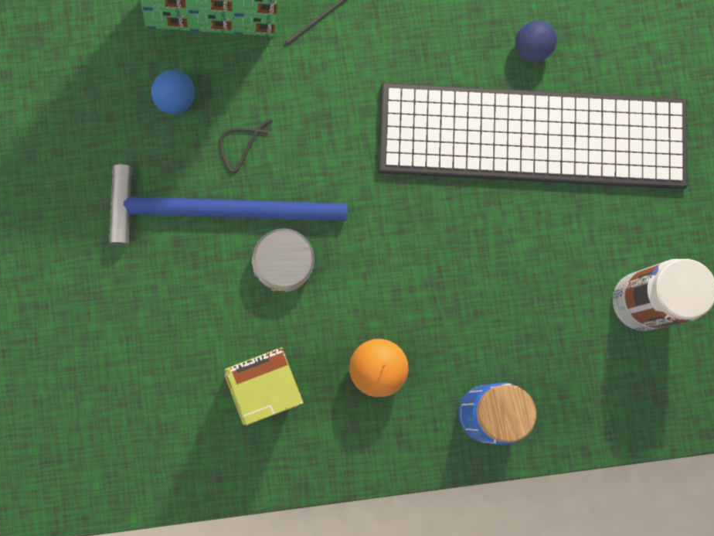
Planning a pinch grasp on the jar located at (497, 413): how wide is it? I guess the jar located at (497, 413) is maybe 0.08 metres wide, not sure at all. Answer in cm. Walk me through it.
Depth ≈ 121.6 cm
Edges: (458, 413), (535, 413)
Size in pixels = 535 - 458 = 77 px
Focal length ≈ 930 px
Actual size = depth × size in pixels / focal length = 121.6 × 77 / 930 = 10.1 cm
